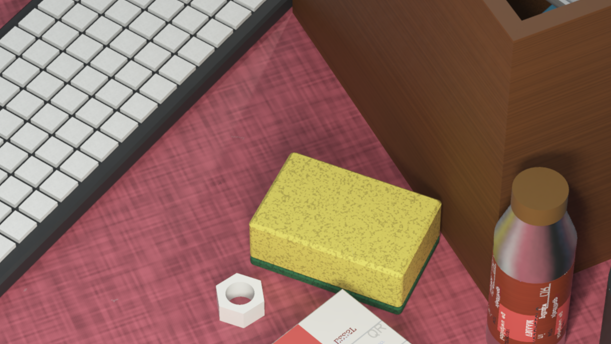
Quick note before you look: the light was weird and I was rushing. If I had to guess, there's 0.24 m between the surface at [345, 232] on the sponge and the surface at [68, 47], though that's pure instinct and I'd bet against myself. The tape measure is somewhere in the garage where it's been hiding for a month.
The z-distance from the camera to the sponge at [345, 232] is 1.49 m.
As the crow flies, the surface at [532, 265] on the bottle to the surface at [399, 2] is 0.17 m.
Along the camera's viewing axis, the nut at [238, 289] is 1.5 m out.
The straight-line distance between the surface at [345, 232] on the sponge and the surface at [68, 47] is 0.23 m.
